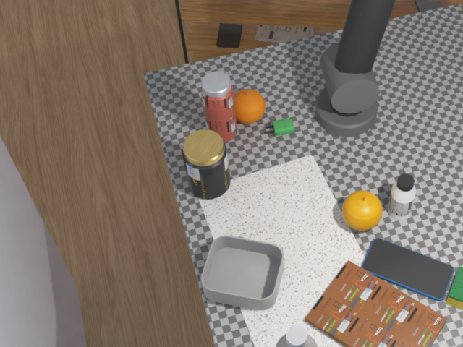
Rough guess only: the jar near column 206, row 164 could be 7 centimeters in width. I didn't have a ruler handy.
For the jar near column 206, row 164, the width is 8 centimeters.
